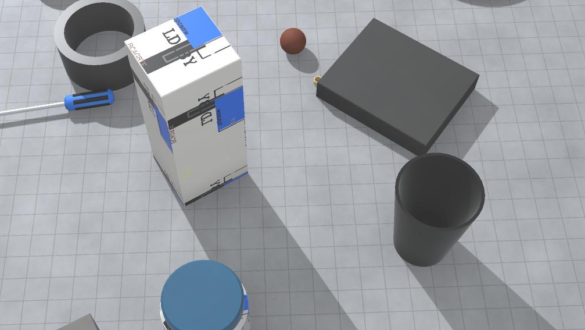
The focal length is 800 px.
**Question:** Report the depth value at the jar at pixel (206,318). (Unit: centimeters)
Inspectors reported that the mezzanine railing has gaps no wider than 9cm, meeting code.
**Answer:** 63cm.

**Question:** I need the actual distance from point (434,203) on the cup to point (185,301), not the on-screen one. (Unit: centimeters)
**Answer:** 27cm.

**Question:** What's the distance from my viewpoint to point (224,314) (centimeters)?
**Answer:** 63cm.

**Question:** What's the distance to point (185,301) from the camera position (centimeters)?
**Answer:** 64cm.

